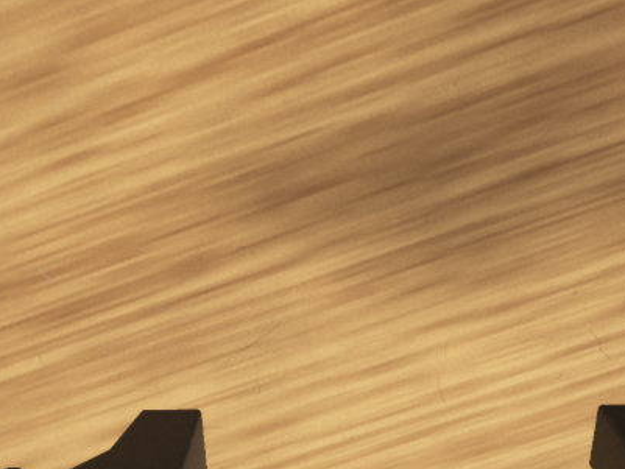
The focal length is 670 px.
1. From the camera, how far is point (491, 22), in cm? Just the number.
16.9
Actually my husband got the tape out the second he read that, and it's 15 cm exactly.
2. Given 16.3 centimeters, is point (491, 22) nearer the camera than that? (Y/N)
Y
